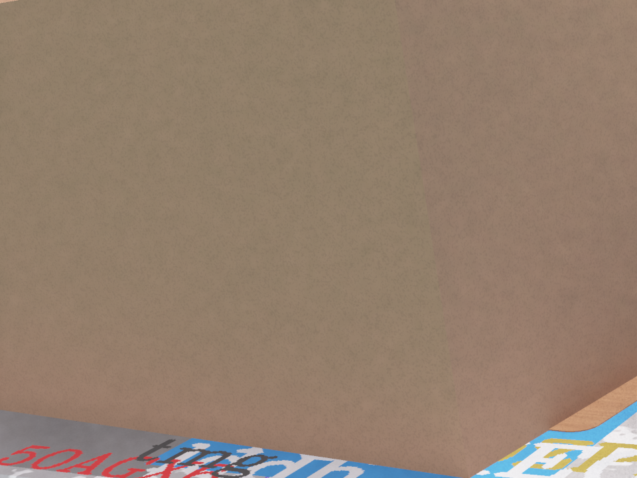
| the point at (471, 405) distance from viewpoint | 49.6 centimetres. |
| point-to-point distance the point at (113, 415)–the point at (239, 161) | 13.9 centimetres. |
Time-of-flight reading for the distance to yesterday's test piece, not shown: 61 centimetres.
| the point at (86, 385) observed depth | 62.2 centimetres. |
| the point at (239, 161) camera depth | 53 centimetres. |
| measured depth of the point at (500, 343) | 50.7 centimetres. |
